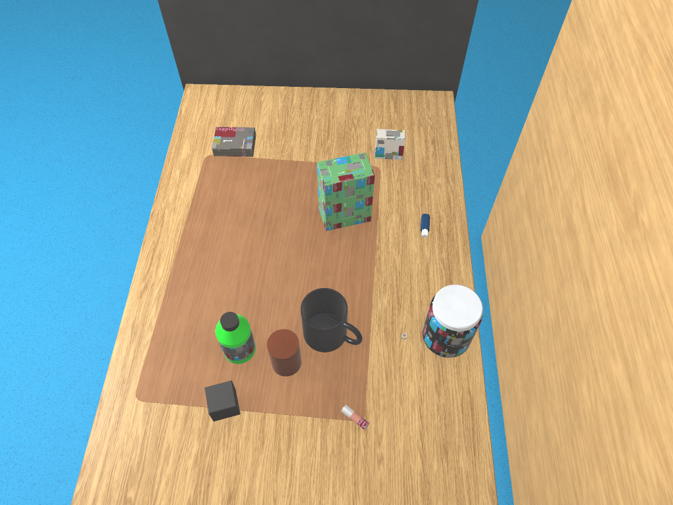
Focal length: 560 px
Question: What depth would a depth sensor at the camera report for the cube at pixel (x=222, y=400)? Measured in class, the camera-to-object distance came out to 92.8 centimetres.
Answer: 92.8 centimetres.

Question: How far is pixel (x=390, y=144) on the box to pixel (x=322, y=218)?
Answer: Roughly 23.2 centimetres.

